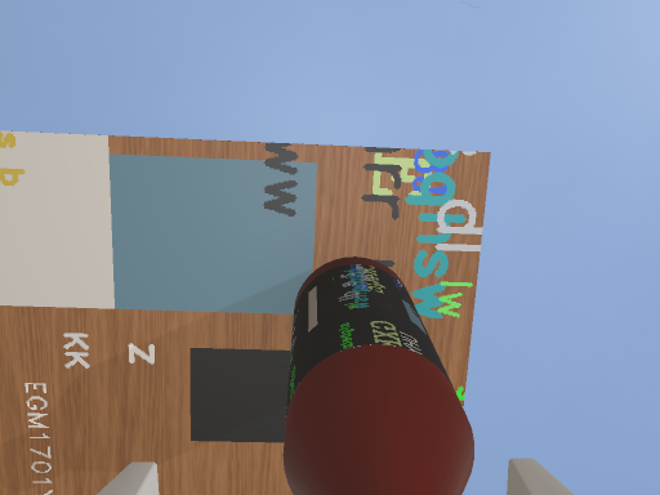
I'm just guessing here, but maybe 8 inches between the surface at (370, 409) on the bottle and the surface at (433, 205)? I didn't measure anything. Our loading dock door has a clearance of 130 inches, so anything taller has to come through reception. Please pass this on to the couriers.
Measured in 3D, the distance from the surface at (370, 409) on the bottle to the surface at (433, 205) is 6 inches.
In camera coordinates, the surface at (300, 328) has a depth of 11 inches.
